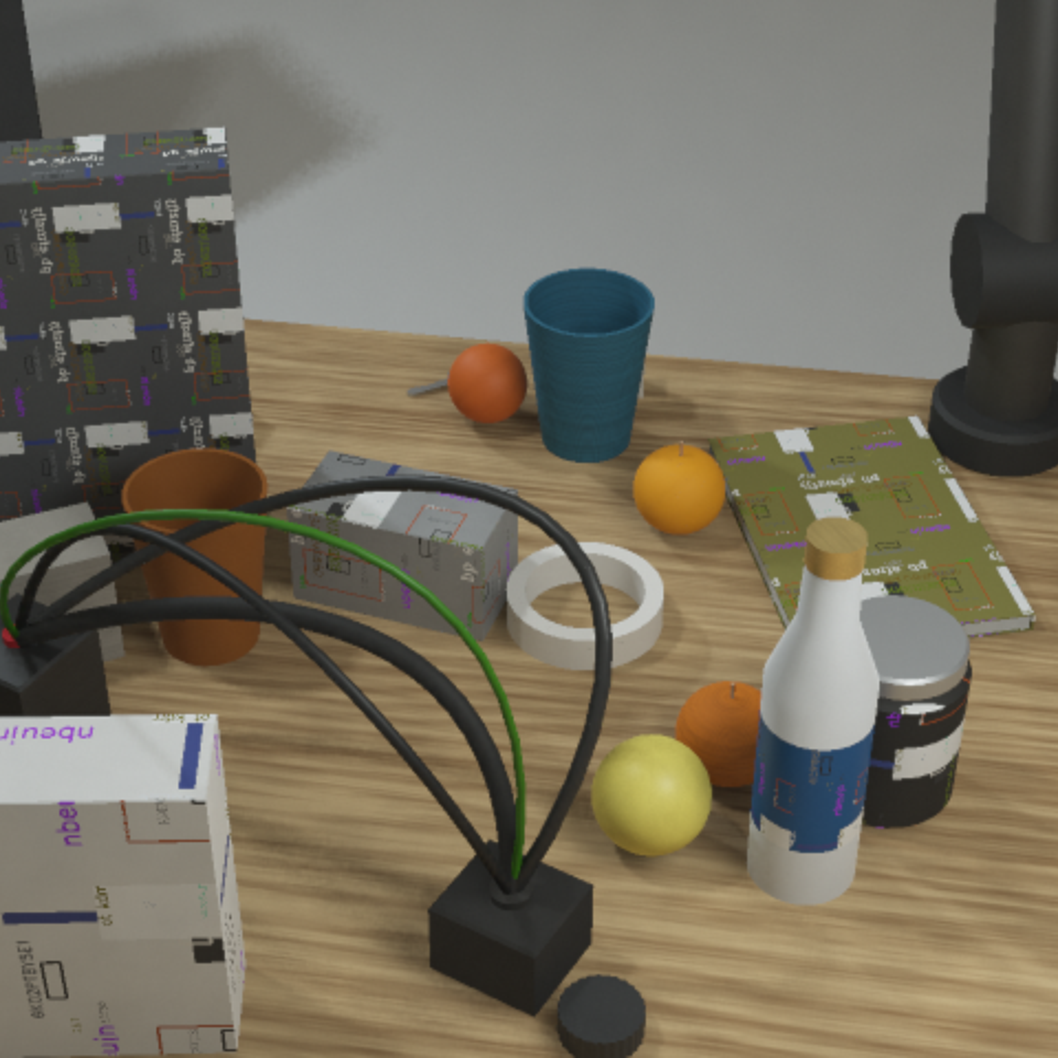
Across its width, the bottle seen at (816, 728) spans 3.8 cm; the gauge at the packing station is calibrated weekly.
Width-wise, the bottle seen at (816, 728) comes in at 3.8 cm.
